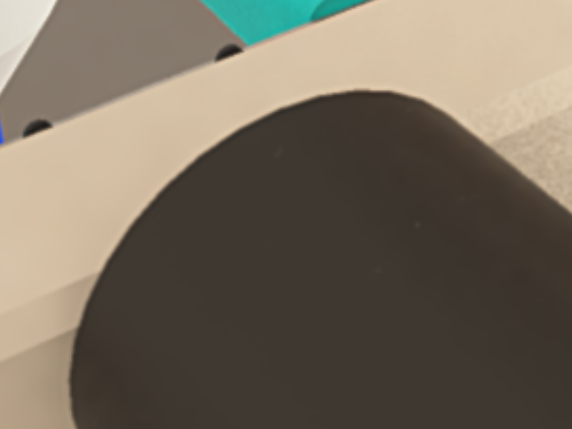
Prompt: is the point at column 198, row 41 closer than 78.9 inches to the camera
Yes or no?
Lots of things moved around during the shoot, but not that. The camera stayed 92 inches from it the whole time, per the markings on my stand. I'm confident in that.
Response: No.

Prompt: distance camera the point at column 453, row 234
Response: 11.3 inches.

